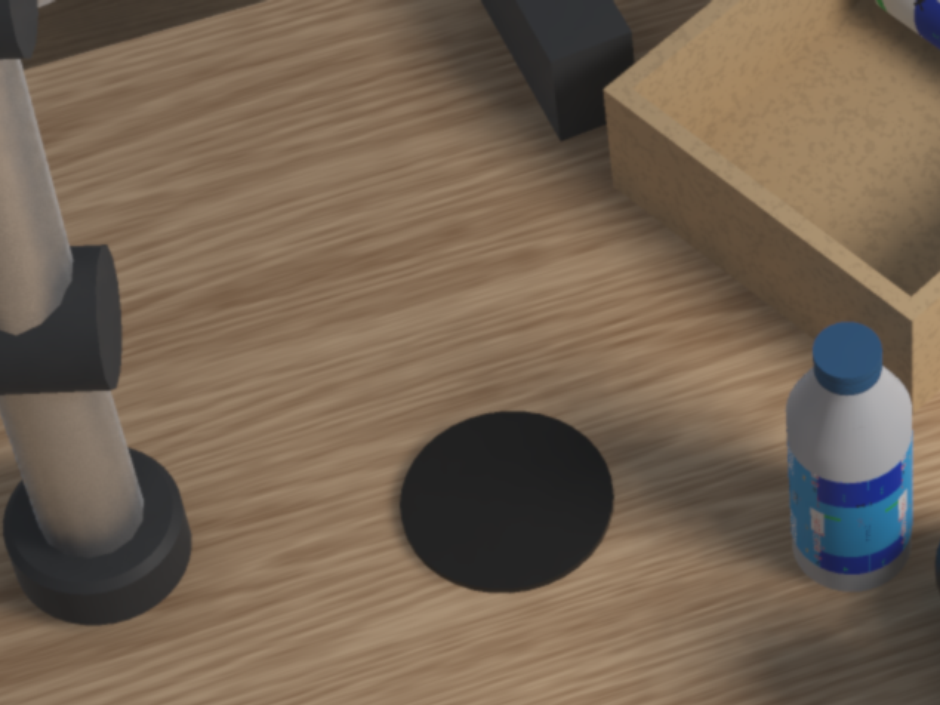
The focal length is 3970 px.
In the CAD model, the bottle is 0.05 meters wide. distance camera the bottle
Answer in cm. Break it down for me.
Physical size = 5.0 cm (as stated)
Endpoints: (788, 456), (911, 456)
Size in pixels = 911 - 788 = 123 px
Depth = focal length * physical size / size in pixels = 3970 * 5.0 / 123 = 161.4 cm
